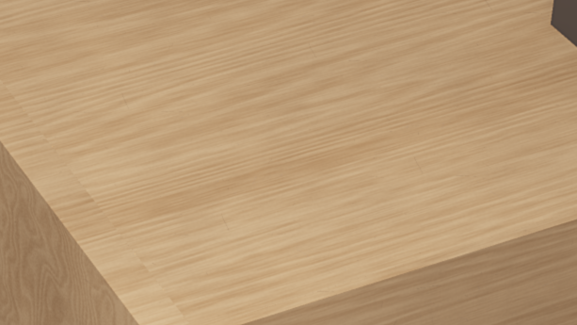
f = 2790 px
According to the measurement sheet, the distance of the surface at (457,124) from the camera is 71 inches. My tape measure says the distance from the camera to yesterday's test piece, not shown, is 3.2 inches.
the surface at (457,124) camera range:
71 inches.
